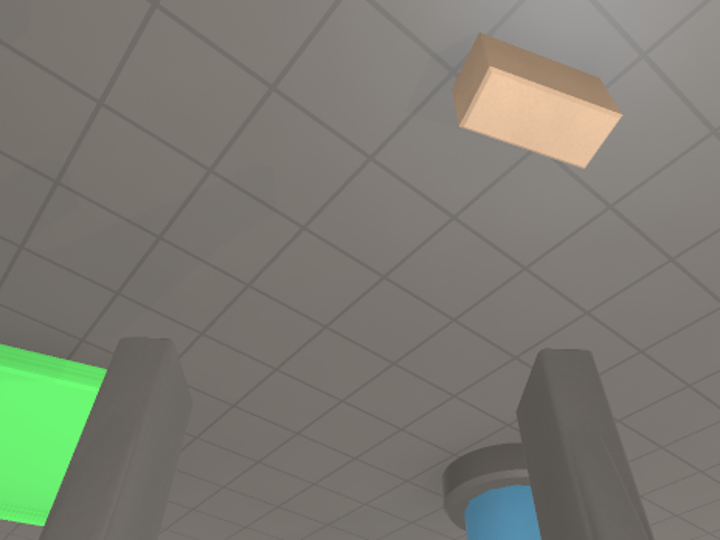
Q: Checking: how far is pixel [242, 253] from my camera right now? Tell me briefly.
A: It's about 253 mm away.
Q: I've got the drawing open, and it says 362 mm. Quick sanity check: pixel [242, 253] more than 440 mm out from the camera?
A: no
